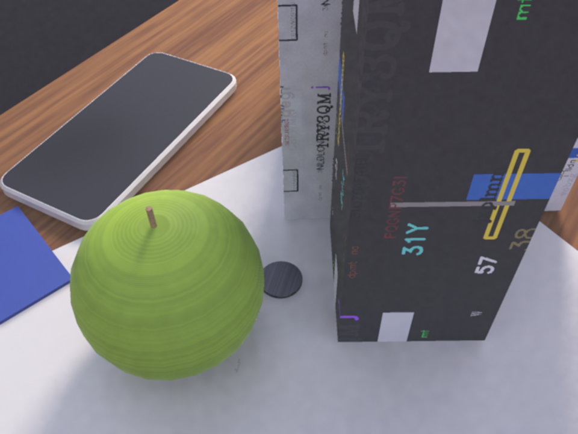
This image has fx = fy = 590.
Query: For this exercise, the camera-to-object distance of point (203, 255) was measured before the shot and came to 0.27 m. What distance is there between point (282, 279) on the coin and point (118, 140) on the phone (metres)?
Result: 0.17 m
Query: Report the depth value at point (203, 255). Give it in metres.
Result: 0.27 m
